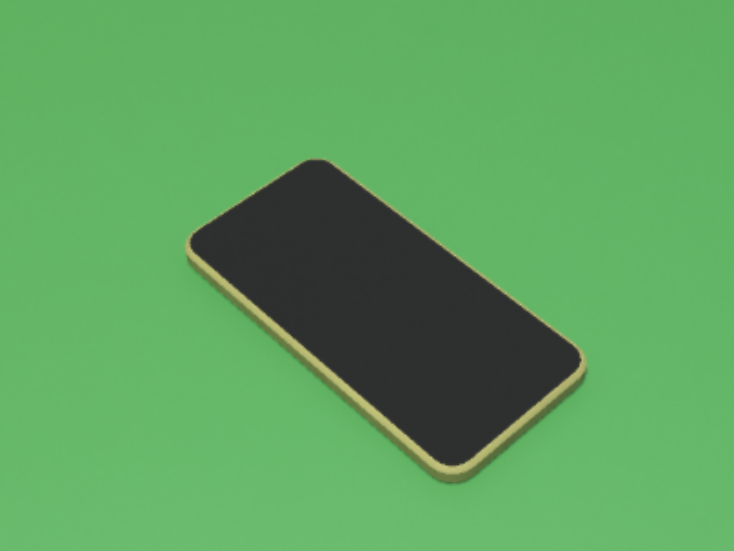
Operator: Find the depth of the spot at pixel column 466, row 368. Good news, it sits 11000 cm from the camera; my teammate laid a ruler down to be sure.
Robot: About 48.8 cm, going by the photo. Is 11000 cm a typo?
